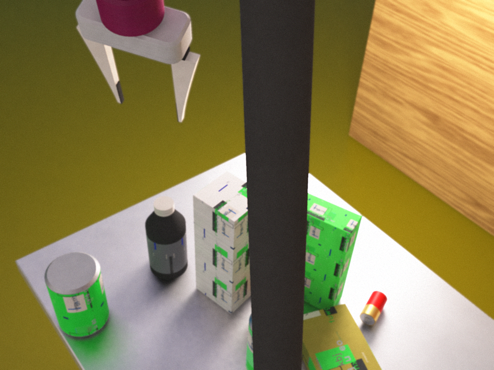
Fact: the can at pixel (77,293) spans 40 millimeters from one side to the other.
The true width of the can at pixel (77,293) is 40 millimeters.
